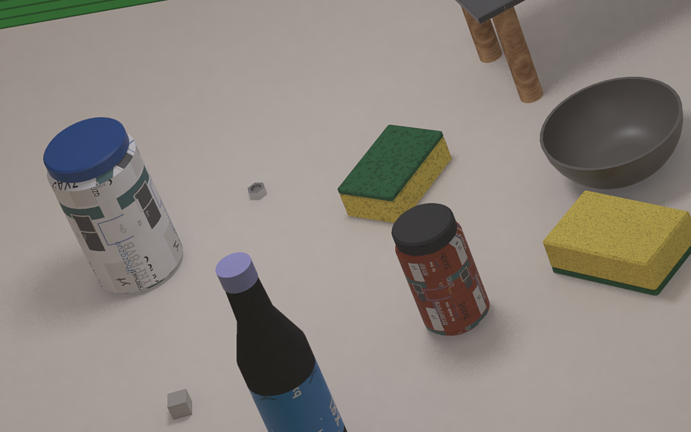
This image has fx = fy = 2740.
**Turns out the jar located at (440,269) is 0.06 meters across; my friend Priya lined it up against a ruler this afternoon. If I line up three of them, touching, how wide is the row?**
0.18 meters.

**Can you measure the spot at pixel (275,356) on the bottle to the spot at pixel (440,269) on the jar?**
0.2 meters.

